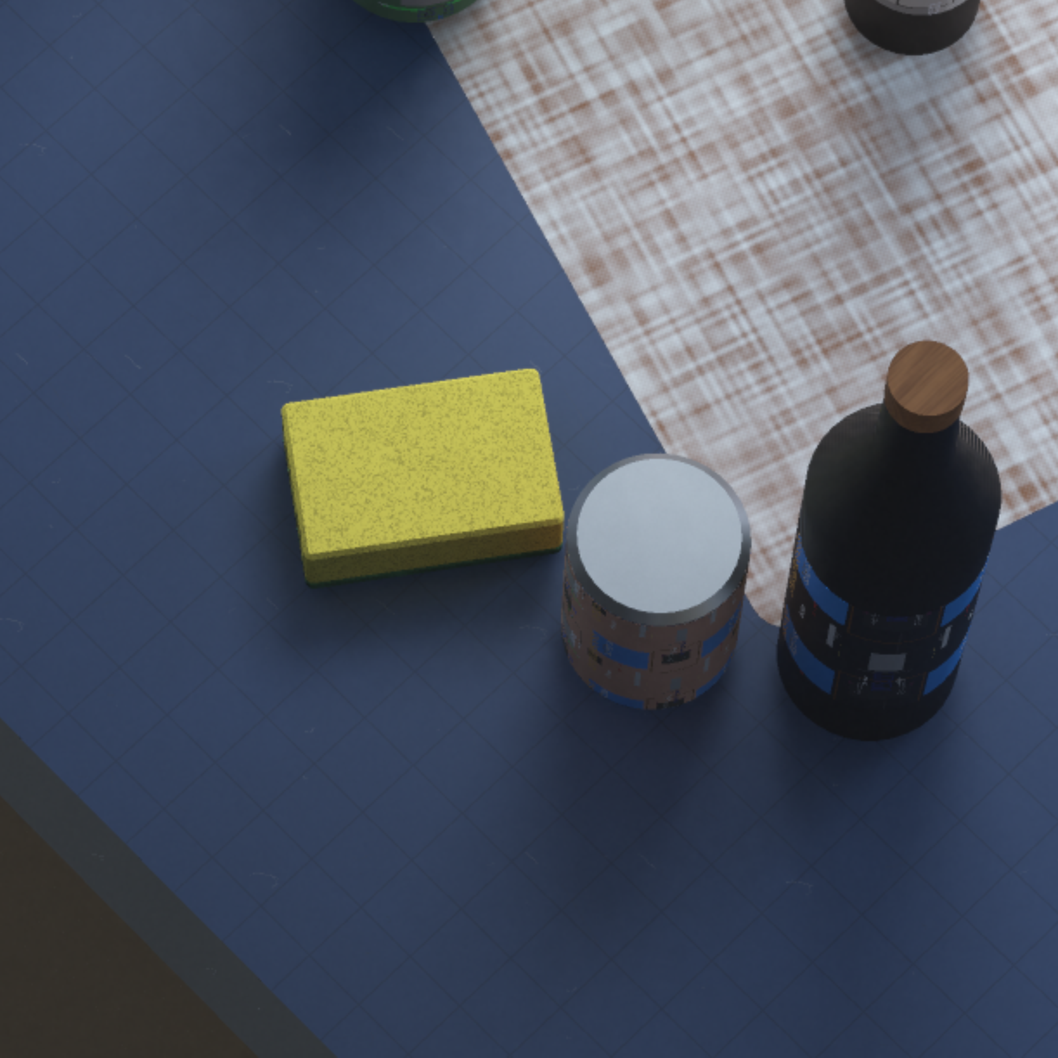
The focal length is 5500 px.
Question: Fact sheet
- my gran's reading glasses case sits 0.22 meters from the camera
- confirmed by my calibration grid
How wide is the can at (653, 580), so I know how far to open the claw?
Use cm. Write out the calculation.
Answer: Distance: about 219.1 cm
Opposite edges: (564, 573), (744, 589)
Size in the image = sqrt((744 - 564)^2 + (589 - 573)^2) = 181 px
Physical size = distance * size in the image / focal length = 219.1 * 181 / 5500 = 7.2 cm
